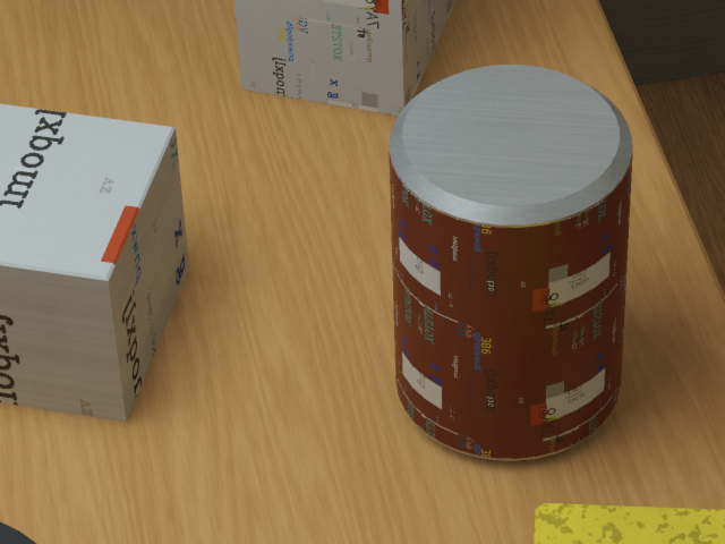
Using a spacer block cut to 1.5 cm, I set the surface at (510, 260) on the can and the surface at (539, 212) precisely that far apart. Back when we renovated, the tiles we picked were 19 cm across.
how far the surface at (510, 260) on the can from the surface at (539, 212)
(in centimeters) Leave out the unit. 1.5
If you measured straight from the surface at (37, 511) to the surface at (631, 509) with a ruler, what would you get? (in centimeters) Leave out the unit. 15.3
